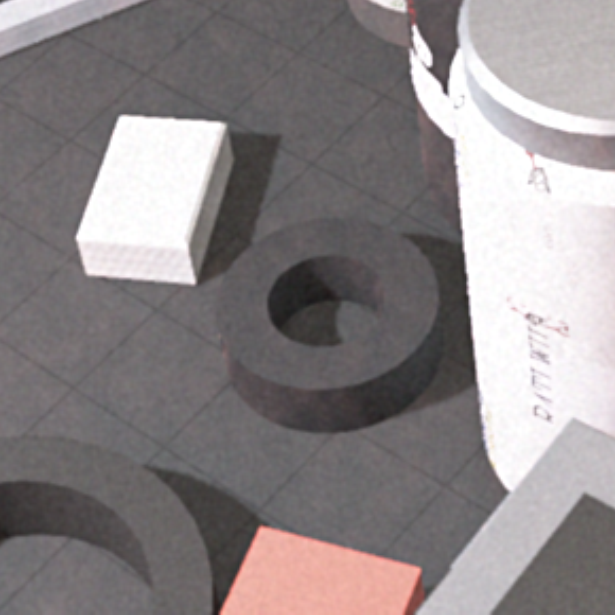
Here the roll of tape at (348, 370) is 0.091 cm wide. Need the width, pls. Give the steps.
0.091 cm can't be right, so I'll go by the picture.
Distance from the camera ≈ 60.8 cm
Endpoints: (220, 337), (440, 313)
Apparent size = sqrt((440 - 220)^2 + (337 - 313)^2) = 221 px
Focal length ≈ 2300 px
True size = distance from the camera * apparent size / focal length = 60.8 * 221 / 2300 = 5.8 cm
